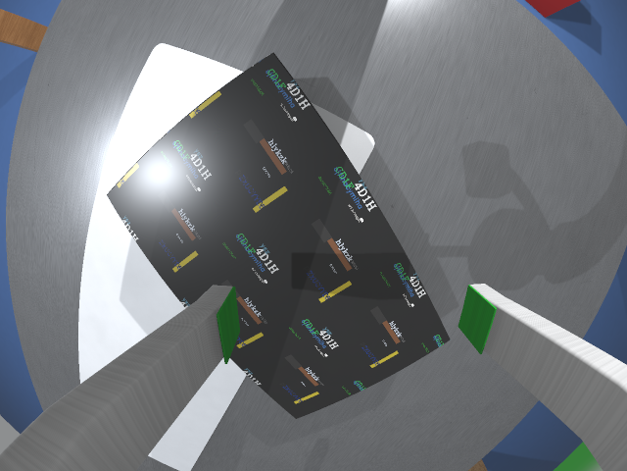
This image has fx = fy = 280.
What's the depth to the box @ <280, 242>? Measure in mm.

Maybe 161 mm.

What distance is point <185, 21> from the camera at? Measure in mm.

Estimated at 171 mm.

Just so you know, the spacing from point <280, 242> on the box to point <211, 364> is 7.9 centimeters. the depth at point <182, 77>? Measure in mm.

Depth: 169 mm.

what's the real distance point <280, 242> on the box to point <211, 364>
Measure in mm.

It comes to 79 mm.

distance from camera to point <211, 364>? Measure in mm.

That's 83 mm.

